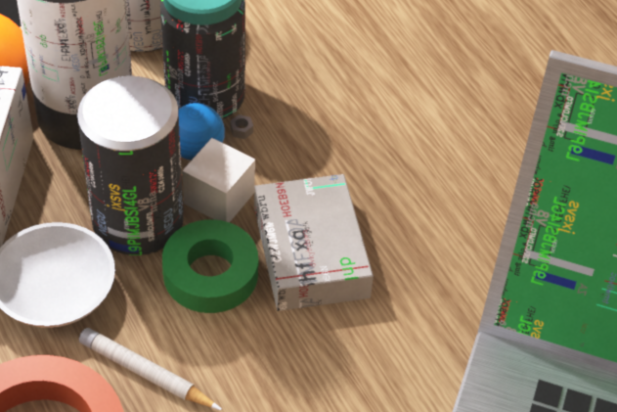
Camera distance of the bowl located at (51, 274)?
94 cm

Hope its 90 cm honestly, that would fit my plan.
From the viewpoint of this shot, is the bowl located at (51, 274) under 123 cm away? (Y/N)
Y

